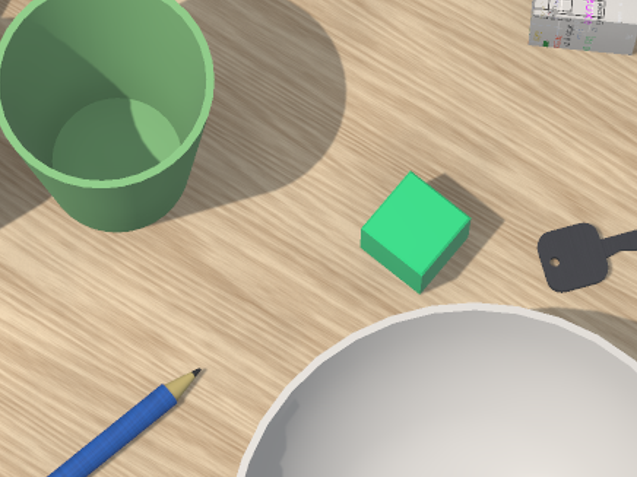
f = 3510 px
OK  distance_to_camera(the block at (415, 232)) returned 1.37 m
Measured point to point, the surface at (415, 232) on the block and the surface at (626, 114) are 0.11 m apart.
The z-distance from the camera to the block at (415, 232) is 1.37 m.
